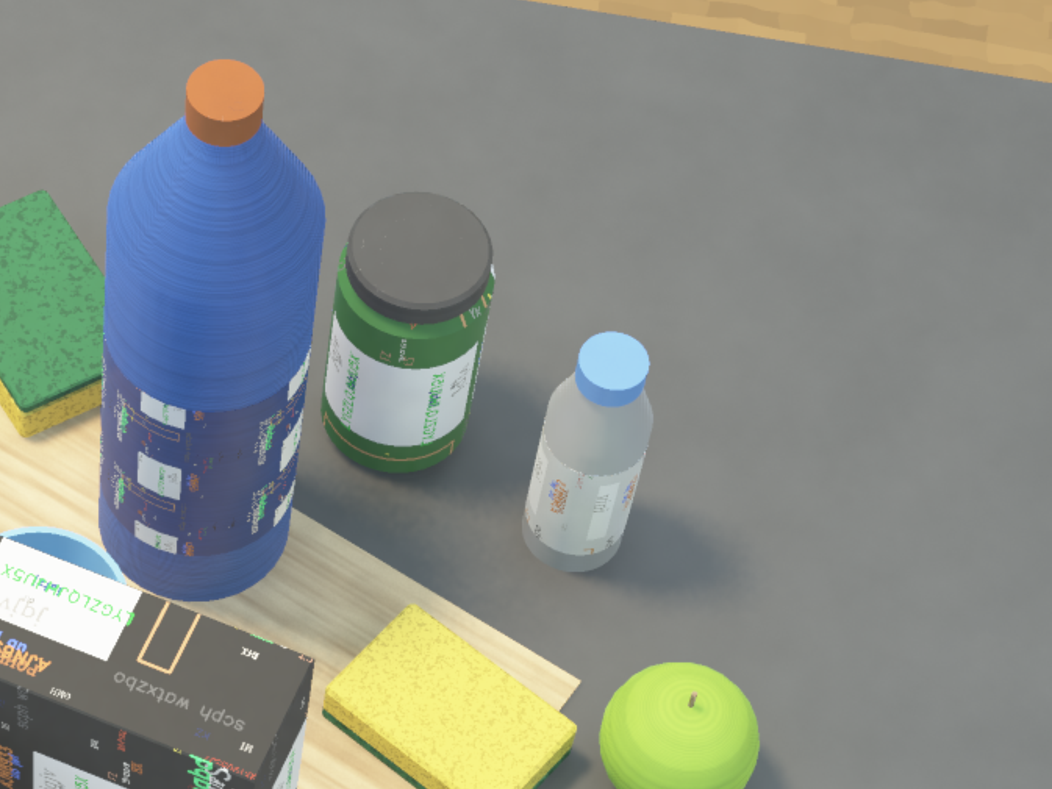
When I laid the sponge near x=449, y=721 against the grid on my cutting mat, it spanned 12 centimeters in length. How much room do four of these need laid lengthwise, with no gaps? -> 48 centimeters.
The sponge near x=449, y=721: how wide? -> 8 centimeters.
